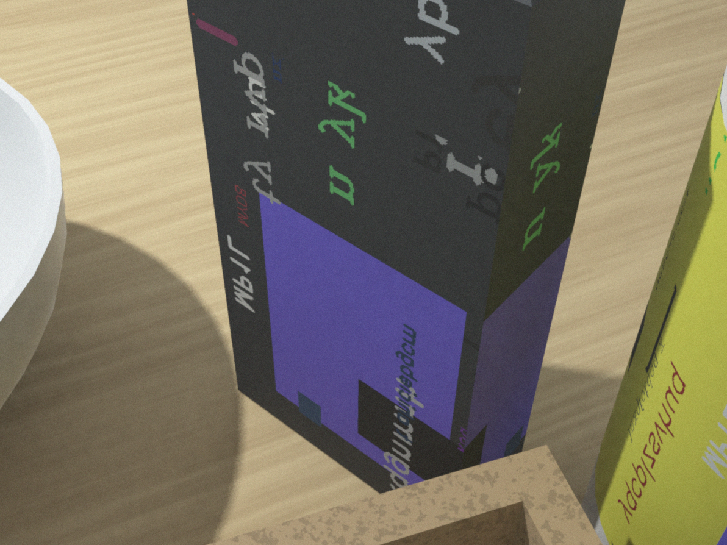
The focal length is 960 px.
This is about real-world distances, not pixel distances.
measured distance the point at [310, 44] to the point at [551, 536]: 110 mm
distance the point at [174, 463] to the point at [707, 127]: 189 mm
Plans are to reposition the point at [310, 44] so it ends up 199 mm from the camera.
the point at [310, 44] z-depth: 193 mm
